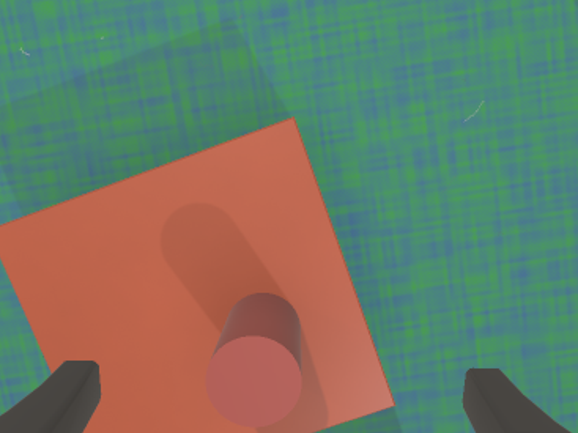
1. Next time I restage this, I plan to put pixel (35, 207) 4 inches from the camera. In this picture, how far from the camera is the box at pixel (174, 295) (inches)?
11.6 inches.
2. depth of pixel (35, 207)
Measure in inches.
15.1 inches.
